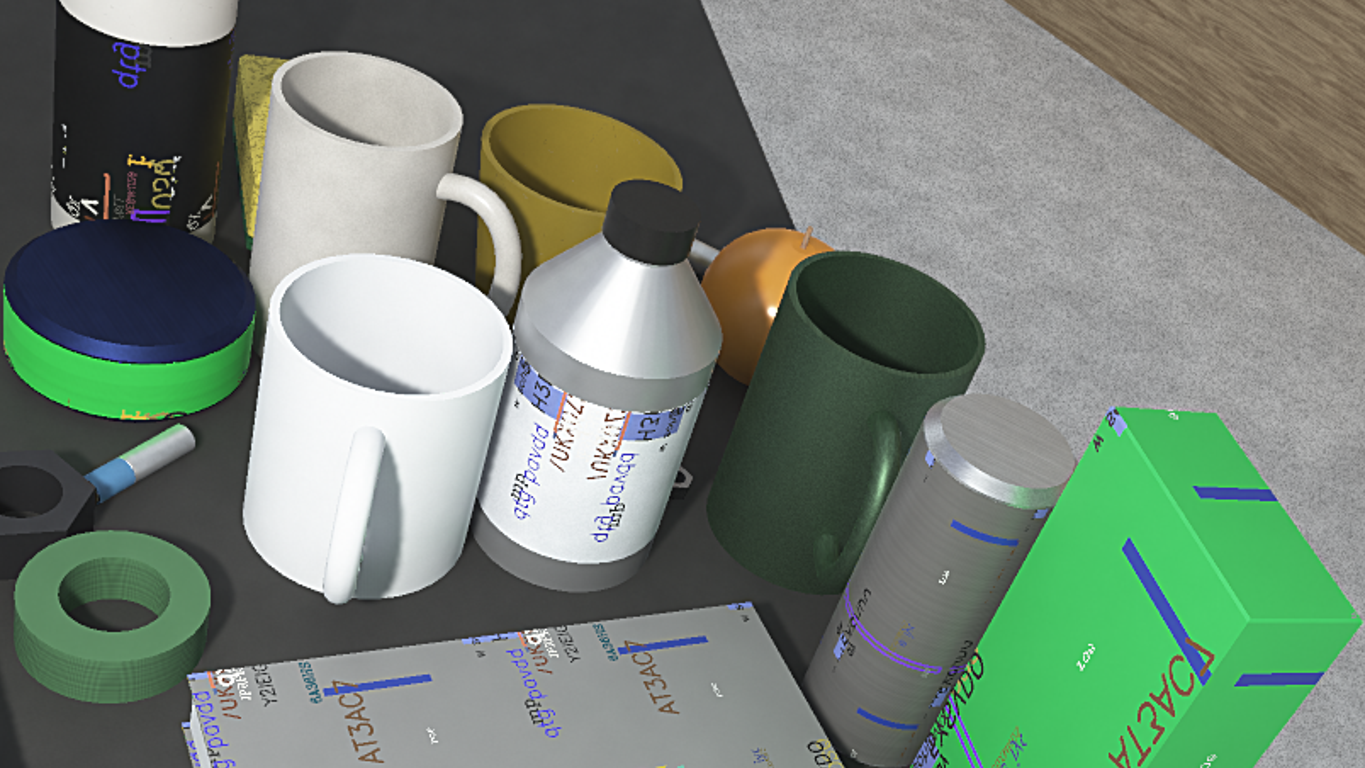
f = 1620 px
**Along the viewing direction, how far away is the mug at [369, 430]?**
Approximately 19.8 in

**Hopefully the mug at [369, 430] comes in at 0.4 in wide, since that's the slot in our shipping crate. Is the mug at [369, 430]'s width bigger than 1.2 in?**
Yes

